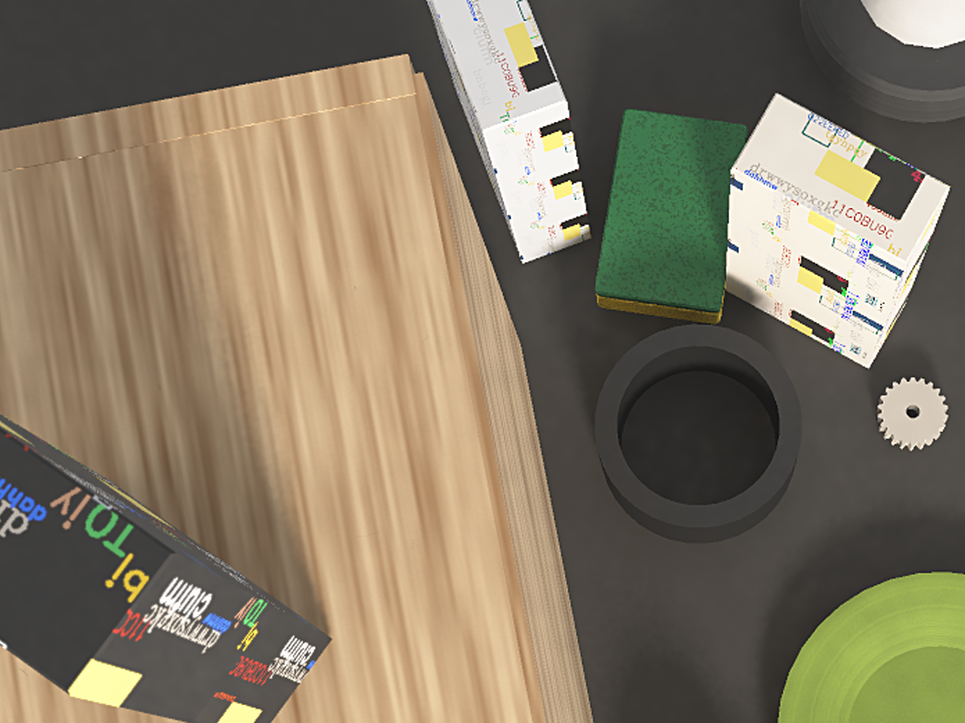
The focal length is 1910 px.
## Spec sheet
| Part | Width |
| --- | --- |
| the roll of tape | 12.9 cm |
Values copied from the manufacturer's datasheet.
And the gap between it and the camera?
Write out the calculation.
Real size ≈ 12.9 cm (as stated)
Edges: (596, 434), (800, 434)
Apparent size = 800 - 596 = 204 px
Depth = focal length · real size / apparent size = 1910 · 12.9 / 204 = 120.8 cm
